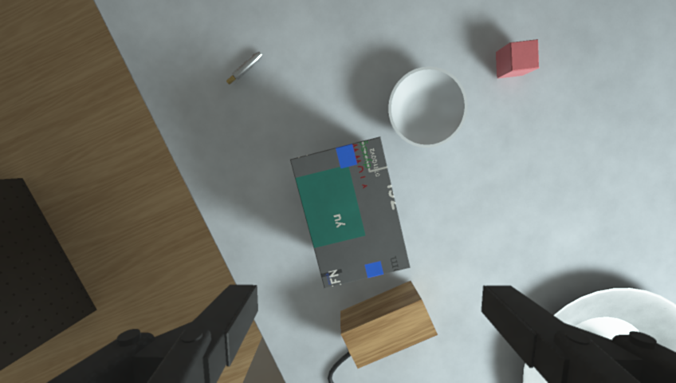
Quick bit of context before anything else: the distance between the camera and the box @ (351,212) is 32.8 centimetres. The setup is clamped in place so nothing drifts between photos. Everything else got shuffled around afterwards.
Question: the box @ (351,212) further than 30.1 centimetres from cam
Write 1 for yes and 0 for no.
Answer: 1

